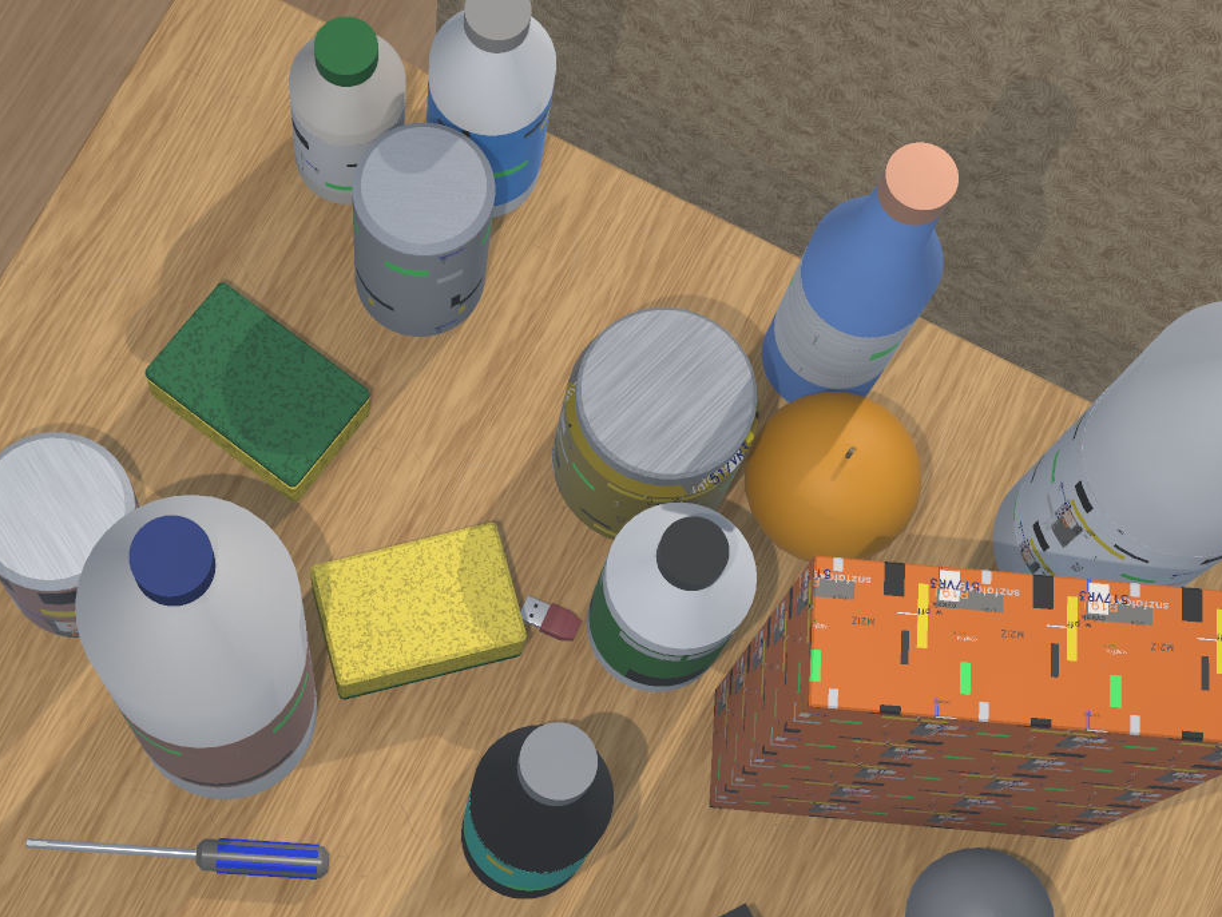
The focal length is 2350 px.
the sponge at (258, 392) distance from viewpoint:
114.6 cm
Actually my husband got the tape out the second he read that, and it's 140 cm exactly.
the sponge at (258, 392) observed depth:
140 cm
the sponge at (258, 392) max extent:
12.1 cm
